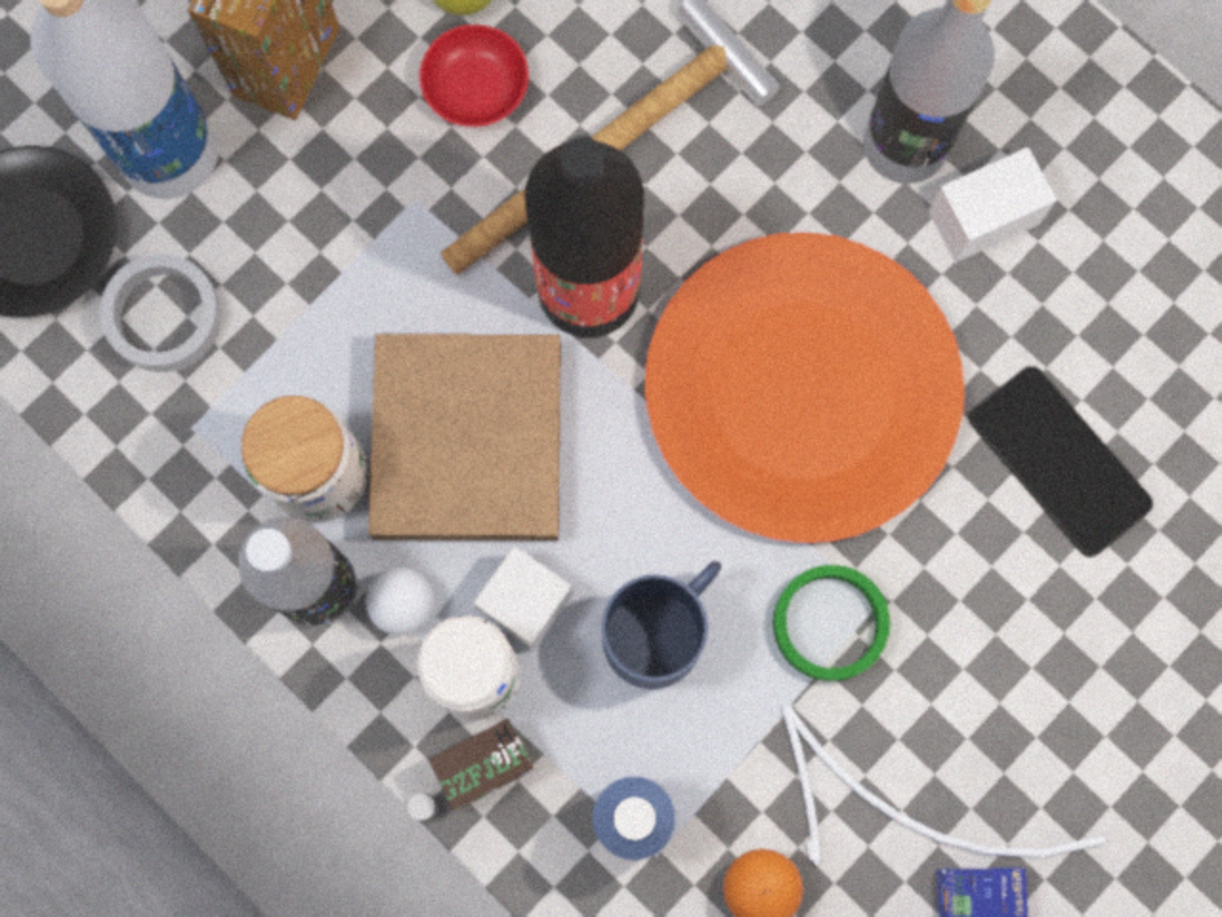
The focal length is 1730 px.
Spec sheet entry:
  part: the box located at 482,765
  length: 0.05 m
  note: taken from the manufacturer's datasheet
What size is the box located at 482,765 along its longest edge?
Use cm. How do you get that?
Real size = 5.0 cm, as given
Answer: 5.0 cm
